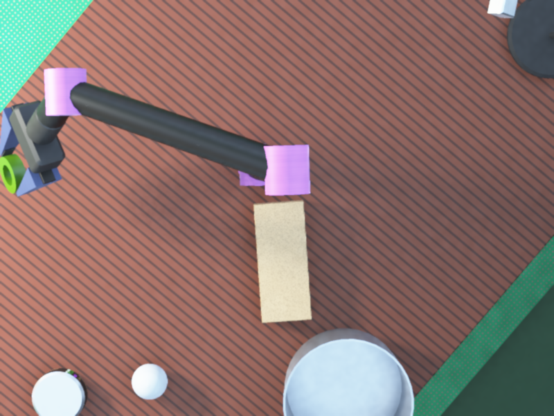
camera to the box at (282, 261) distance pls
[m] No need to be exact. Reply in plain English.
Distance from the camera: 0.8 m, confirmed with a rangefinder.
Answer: 0.8 m from the camera.
